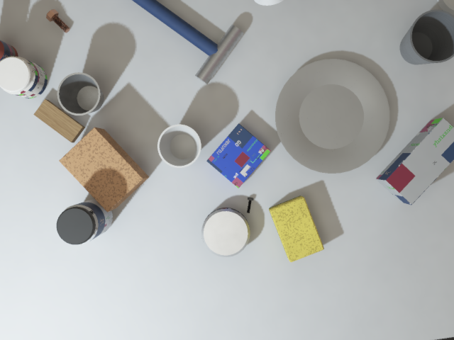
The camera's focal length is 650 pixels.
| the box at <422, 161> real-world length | 14.9 cm |
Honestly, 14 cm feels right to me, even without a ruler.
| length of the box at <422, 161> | 14.9 cm |
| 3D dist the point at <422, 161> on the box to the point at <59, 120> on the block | 62.7 cm |
